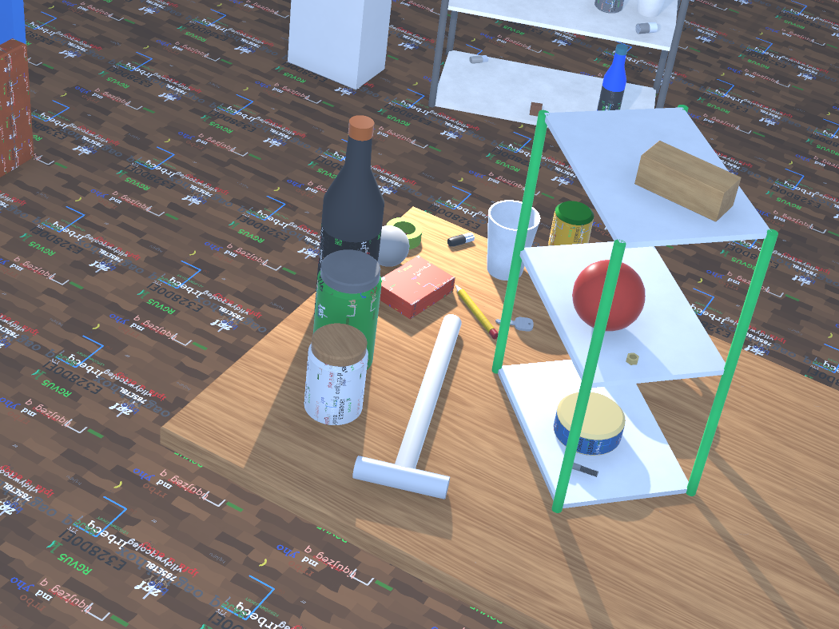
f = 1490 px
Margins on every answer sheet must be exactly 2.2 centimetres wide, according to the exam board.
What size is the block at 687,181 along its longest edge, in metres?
0.11 meters
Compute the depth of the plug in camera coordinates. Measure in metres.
2.12 meters
